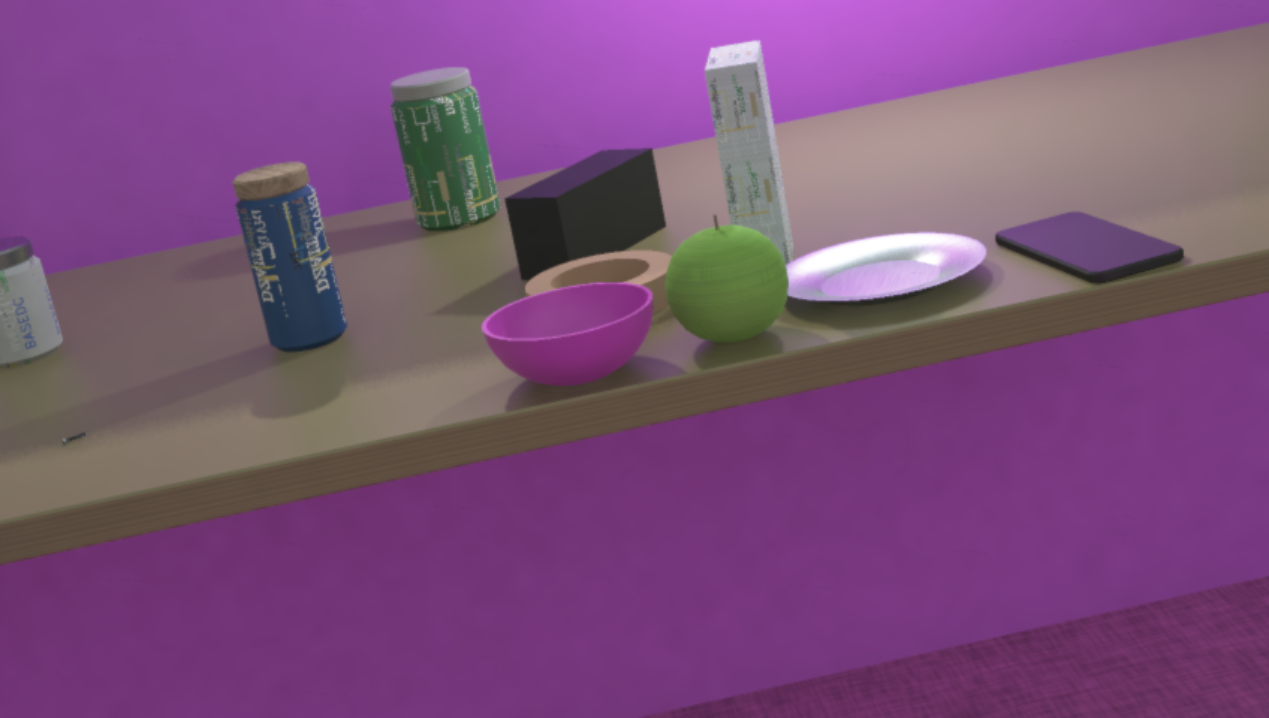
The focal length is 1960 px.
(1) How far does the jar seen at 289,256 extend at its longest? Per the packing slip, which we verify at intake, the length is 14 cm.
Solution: 14 cm
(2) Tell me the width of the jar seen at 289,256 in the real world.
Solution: 6 cm
